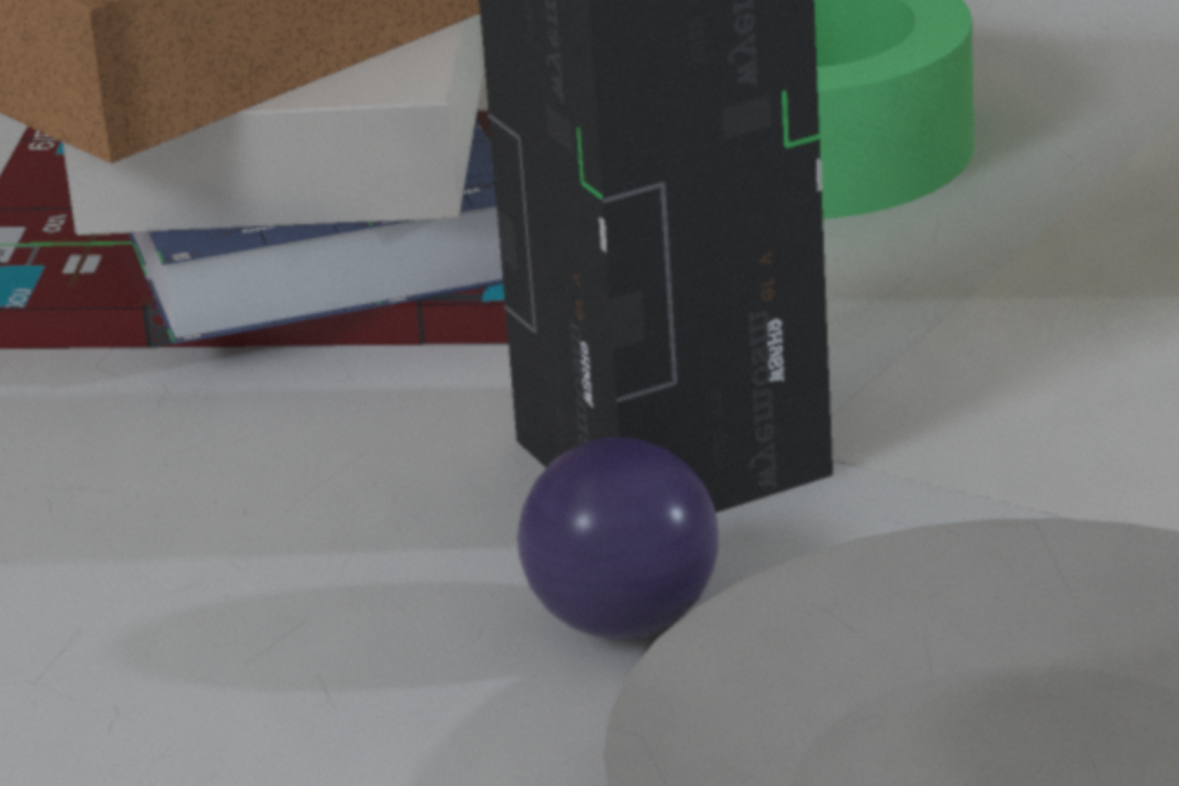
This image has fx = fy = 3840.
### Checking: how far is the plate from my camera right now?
40 inches

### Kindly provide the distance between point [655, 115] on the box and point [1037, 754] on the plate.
8 inches

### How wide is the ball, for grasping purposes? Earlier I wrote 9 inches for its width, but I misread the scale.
2 inches

